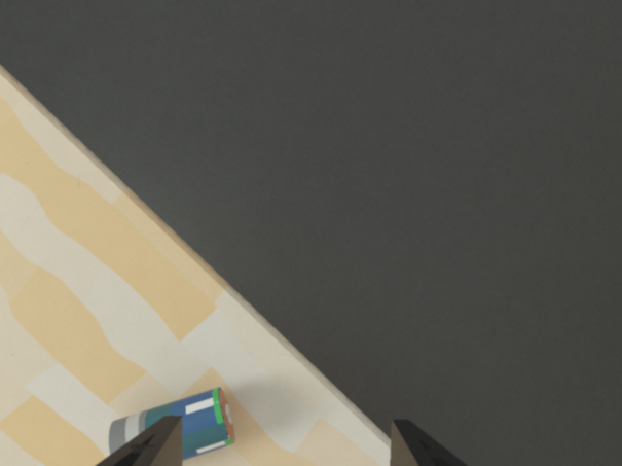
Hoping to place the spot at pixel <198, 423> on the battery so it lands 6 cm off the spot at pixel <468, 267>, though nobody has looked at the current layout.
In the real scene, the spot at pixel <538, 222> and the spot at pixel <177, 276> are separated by 103 cm, point to point.
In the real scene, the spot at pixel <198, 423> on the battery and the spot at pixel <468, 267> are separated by 95 cm, point to point.
